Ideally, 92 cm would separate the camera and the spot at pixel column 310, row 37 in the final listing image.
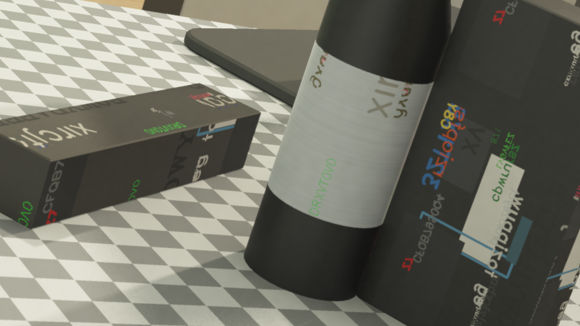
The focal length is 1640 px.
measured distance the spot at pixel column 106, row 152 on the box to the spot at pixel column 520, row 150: 19.8 cm
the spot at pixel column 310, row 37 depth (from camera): 124.6 cm
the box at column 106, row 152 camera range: 78.9 cm
